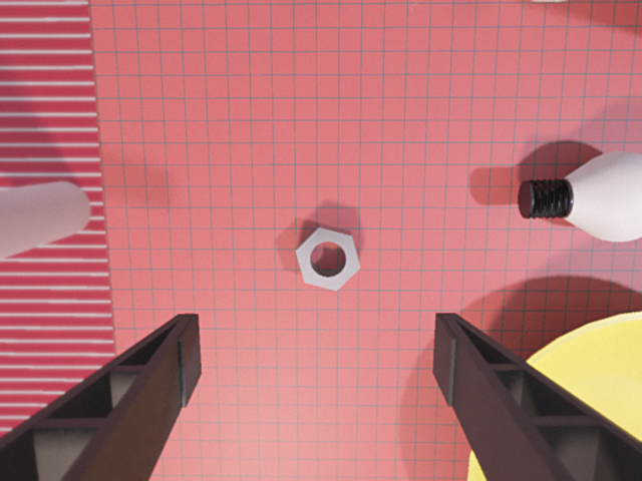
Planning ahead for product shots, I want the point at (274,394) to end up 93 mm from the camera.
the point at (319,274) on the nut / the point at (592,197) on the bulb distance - 116 mm
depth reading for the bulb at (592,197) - 207 mm
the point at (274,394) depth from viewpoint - 257 mm
